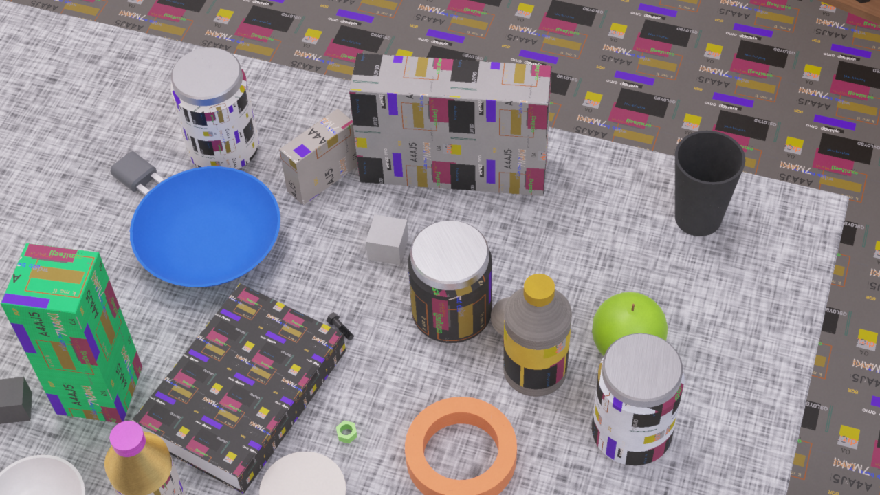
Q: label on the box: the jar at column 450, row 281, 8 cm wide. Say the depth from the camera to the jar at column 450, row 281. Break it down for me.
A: True size ≈ 8.0 cm (as stated)
Opposite edges: (409, 281), (491, 281)
Size in the image = 491 − 409 = 82 px
Focal length ≈ 1420 px
Distance from the camera = focal length × true size / size in the image = 1420 × 8.0 / 82 = 138.5 cm
